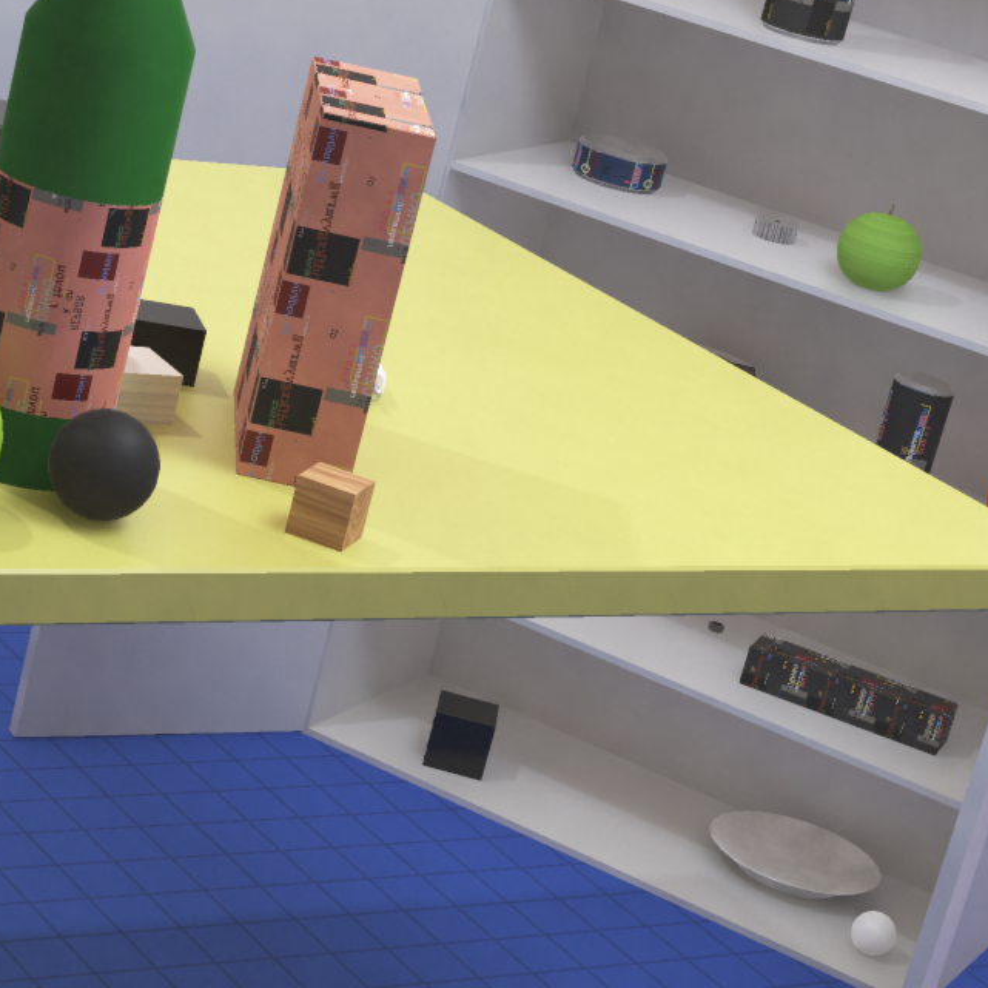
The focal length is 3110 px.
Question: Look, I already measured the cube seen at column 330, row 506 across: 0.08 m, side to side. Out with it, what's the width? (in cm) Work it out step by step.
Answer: Actual size ≈ 8.0 cm (from the question)
No estimate is needed, so the answer is 8.0 cm.
